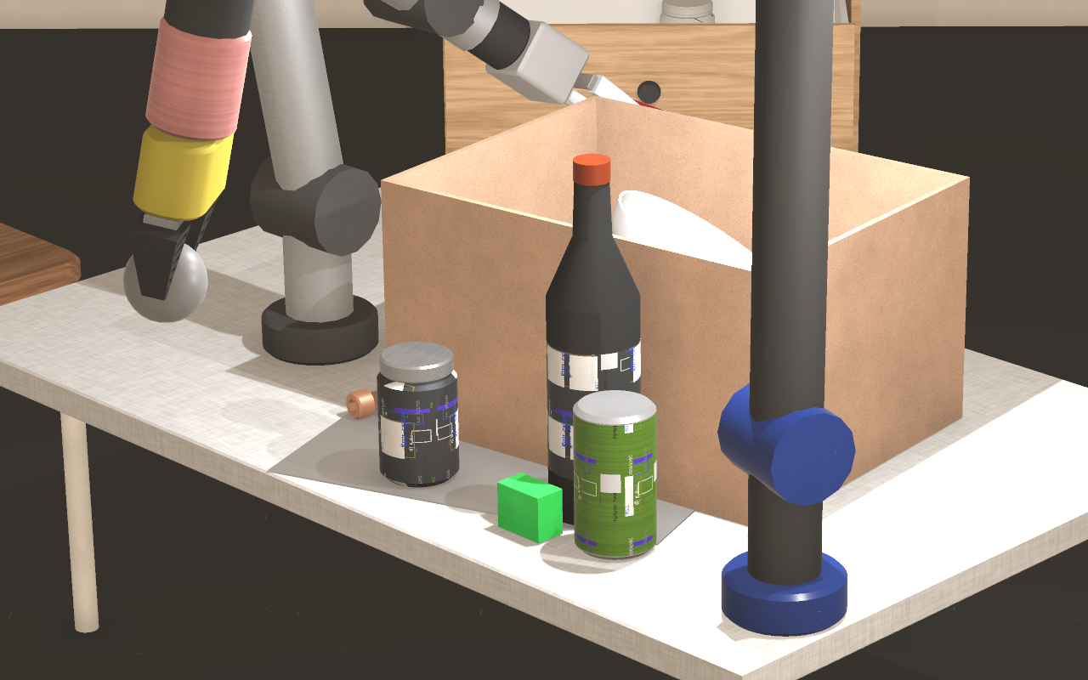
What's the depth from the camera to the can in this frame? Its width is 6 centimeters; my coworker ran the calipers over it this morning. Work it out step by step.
Physical size = 6.0 cm (given)
Opposite edges: (574, 475), (656, 475)
Size in pixels = 656 - 574 = 82 px
Focal length ~ 3530 px
Depth = focal length * physical size / size in pixels = 3530 * 6.0 / 82 = 258.3 cm
